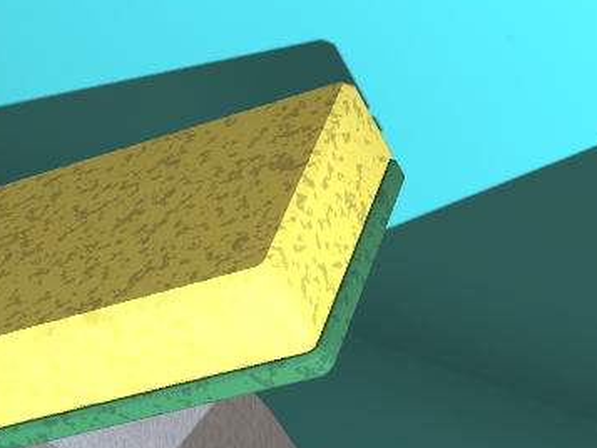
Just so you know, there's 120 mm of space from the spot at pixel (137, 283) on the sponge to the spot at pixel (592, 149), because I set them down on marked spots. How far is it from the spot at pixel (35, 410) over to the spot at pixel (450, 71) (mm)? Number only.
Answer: 127
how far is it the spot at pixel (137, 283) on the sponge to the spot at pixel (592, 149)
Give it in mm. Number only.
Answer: 120
